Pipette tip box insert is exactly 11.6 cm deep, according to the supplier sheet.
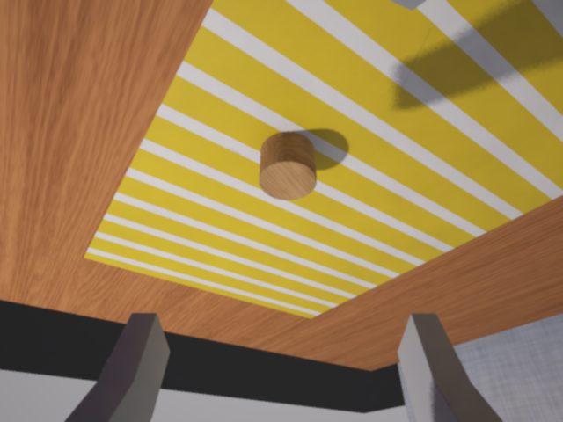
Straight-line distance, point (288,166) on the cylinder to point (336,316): 29.3 cm.
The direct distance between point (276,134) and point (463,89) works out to 10.2 cm.
